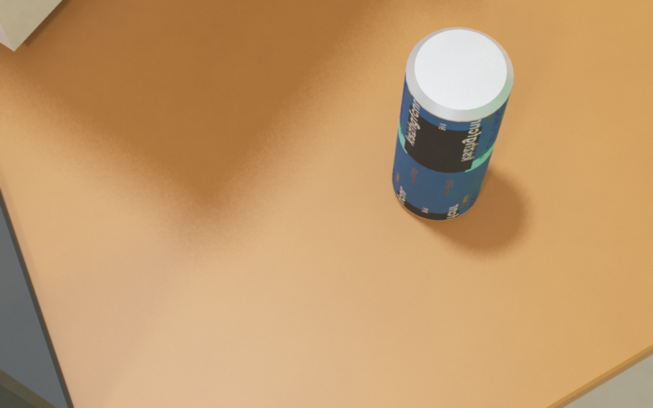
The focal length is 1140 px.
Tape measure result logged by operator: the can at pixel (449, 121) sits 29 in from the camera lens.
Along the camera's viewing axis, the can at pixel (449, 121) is 29 in out.
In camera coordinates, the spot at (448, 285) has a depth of 34 in.
